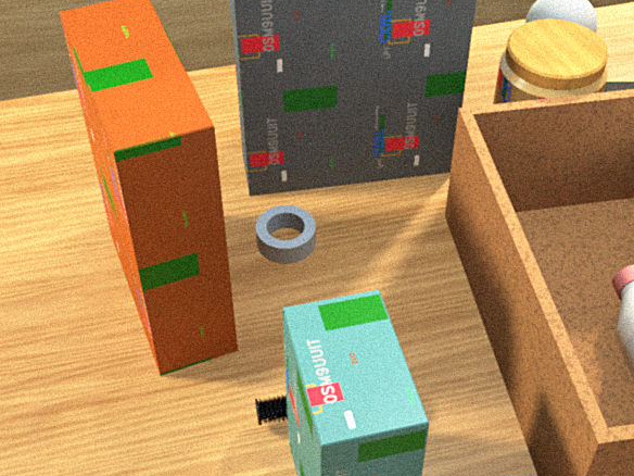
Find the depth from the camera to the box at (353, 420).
20.3 inches.
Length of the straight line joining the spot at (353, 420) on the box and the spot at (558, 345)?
6 inches.
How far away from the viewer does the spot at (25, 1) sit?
41.5 inches.
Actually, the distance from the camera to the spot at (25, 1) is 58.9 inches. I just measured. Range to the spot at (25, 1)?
58.9 inches.
